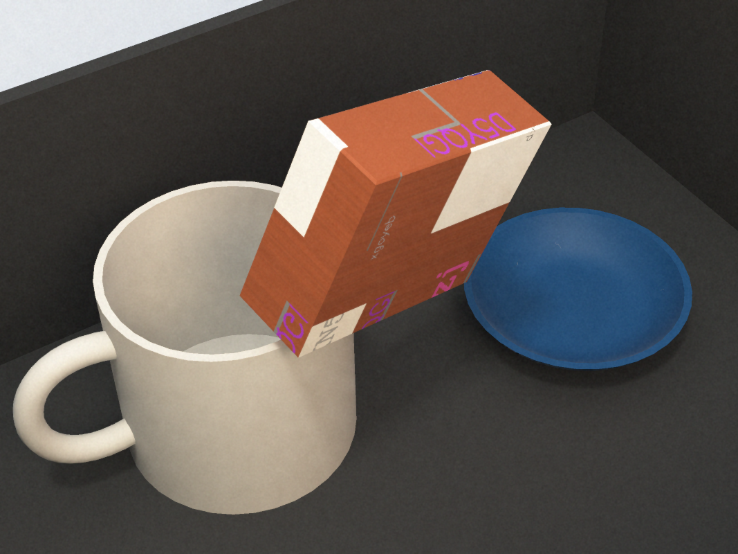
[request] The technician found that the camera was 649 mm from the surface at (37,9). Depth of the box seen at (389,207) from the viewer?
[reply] 349 mm
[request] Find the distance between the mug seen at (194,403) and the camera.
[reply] 400 mm
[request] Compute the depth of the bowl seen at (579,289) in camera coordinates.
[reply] 503 mm
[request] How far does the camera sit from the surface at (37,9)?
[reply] 649 mm
